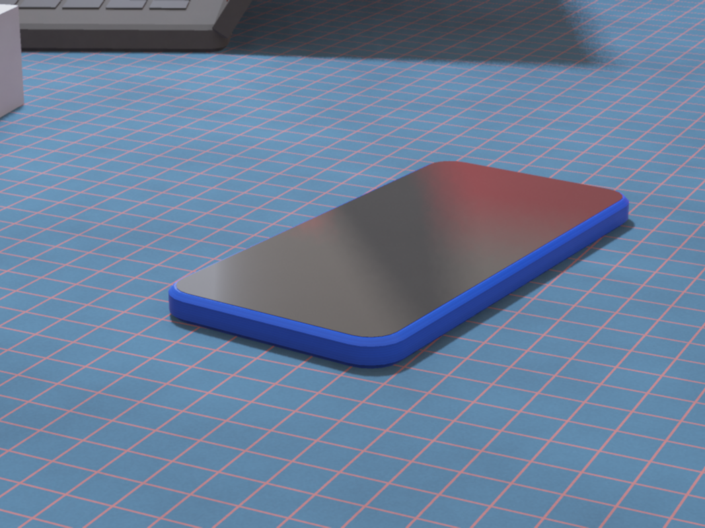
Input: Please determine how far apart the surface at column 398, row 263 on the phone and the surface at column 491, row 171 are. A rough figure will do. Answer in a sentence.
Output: They're about 4 in apart.
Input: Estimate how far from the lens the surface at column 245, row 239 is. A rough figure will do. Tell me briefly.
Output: 21 in.
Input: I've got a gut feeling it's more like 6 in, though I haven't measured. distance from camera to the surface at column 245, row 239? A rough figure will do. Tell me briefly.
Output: 21 in, roughly.
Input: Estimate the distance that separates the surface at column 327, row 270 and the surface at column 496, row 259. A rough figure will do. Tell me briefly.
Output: roughly 2 in
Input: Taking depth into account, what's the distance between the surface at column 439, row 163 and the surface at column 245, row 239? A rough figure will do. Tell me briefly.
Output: Straight line: 3 in.
